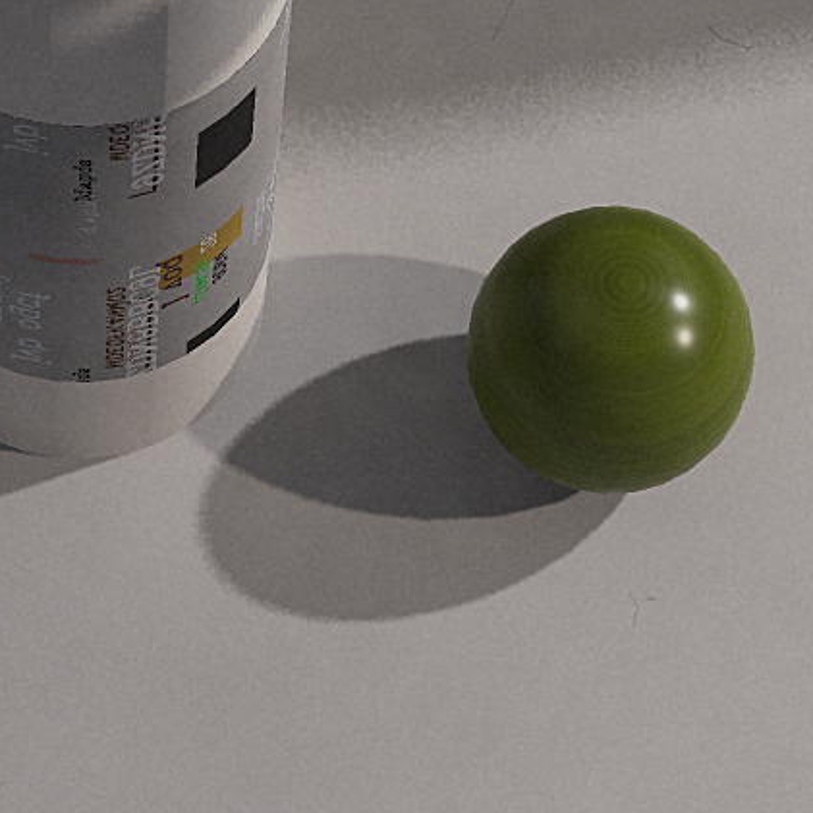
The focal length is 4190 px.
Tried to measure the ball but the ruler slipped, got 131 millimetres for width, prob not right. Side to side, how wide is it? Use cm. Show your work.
Depth ~ 95.6 cm
Edges: (508, 248), (712, 451)
Span in pixels = sqrt((712 - 508)**2 + (451 - 248)**2) = 288 px
Real span = depth * span in pixels / focal length = 95.6 * 288 / 4190 = 6.6 cm
